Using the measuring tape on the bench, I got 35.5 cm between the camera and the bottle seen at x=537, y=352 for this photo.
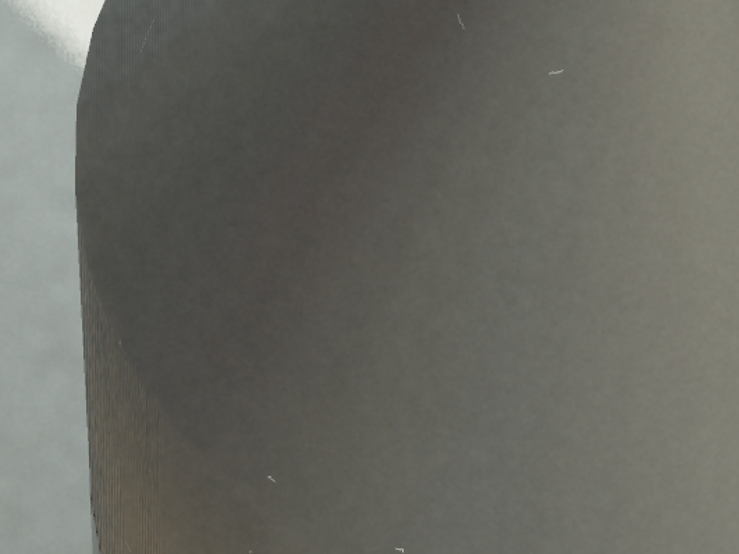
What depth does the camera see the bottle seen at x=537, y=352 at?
35.5 cm

